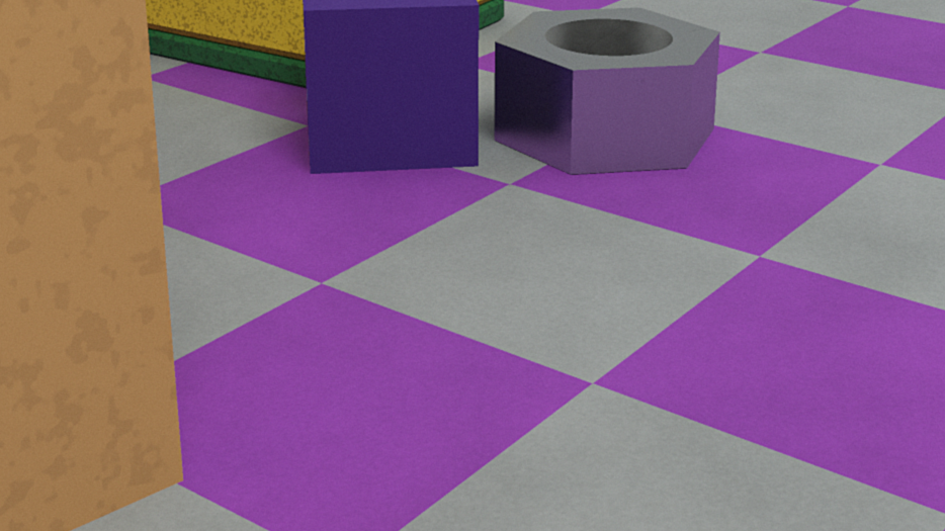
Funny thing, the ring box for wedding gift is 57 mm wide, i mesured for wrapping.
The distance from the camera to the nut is 261 mm.
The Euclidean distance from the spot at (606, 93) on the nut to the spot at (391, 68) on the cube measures 39 mm.
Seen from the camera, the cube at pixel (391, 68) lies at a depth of 261 mm.
